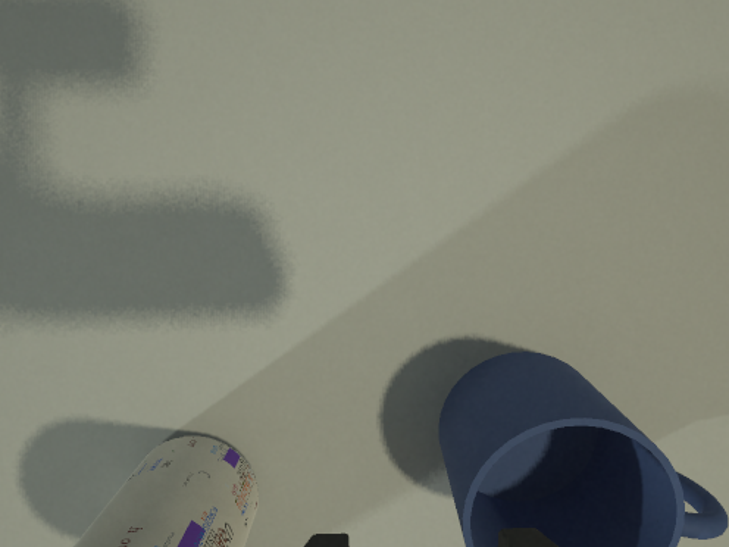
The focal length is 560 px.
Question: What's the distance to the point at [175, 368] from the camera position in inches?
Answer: 11.1 inches

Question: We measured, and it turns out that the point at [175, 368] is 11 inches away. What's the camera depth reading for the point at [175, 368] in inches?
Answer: 11 inches

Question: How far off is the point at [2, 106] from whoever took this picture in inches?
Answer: 10.2 inches

